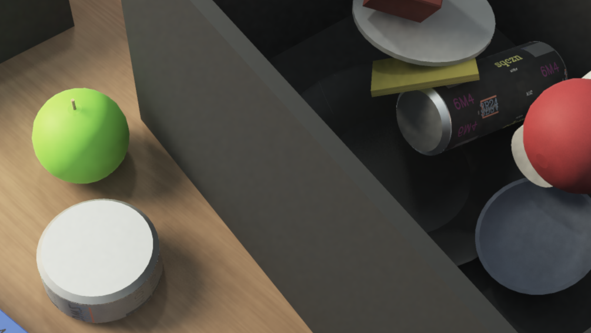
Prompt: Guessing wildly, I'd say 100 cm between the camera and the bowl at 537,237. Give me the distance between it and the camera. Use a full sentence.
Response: The camera sees the bowl at 537,237 at a depth of 80 cm.

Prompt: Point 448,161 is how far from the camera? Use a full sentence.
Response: Seen from the camera, point 448,161 lies at a depth of 86.8 cm.

